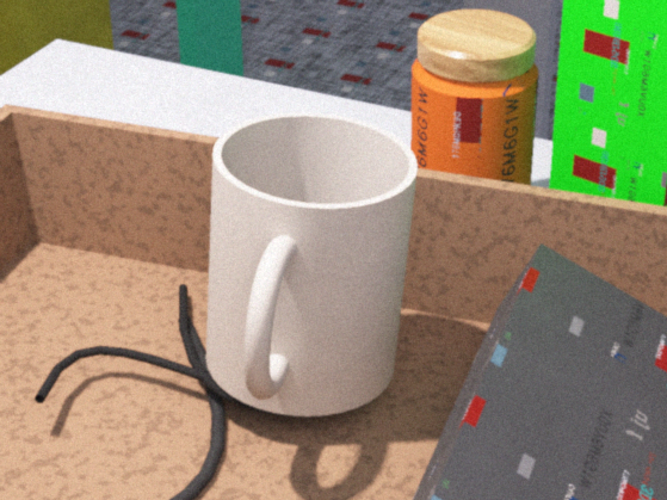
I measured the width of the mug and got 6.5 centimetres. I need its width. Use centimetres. 6.5 centimetres
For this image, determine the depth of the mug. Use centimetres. 47.6 centimetres
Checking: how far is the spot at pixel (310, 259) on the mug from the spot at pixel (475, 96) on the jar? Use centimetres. 13.1 centimetres
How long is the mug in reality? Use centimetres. 10.4 centimetres
